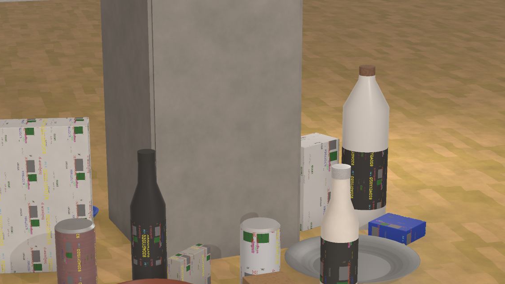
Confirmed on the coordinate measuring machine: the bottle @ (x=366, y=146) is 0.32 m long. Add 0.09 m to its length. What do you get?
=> 0.41 m.
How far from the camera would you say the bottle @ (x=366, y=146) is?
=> ~2.06 m.
